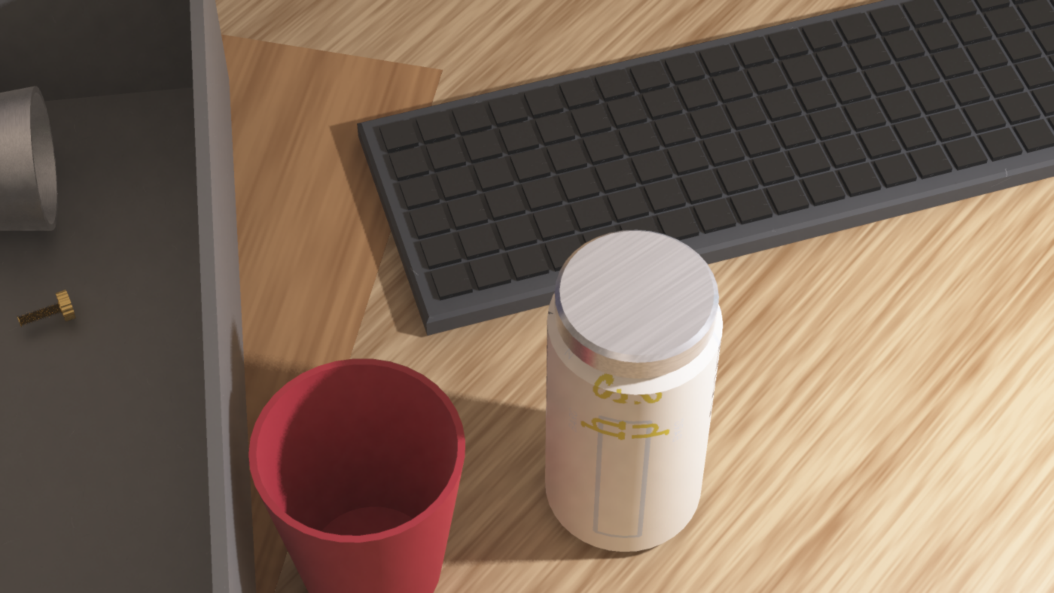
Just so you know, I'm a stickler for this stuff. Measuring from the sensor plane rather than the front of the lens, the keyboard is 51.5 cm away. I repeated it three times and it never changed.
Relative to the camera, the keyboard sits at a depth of 51.5 cm.
